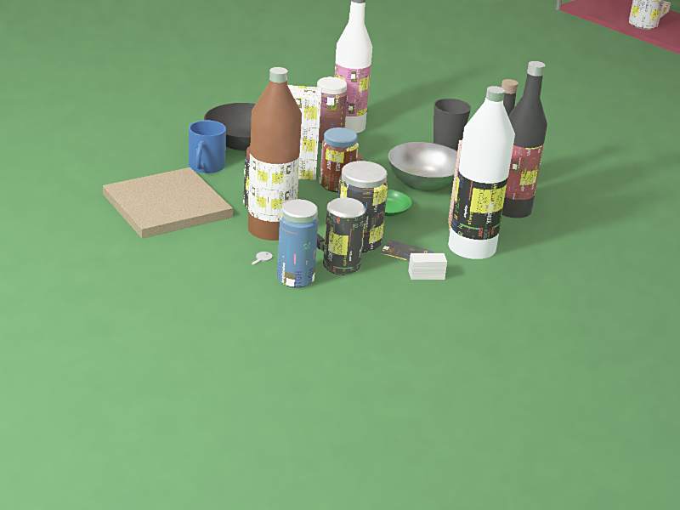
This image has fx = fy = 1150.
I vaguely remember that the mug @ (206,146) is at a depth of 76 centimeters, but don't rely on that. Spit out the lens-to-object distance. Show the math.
True span: about 7.0 cm
Opposite edges: (189, 147), (224, 147)
Span in the image = 224 - 189 = 35 px
Depth = focal length * true span / span in the image = 1150 * 7.0 / 35 = 230.0 cm
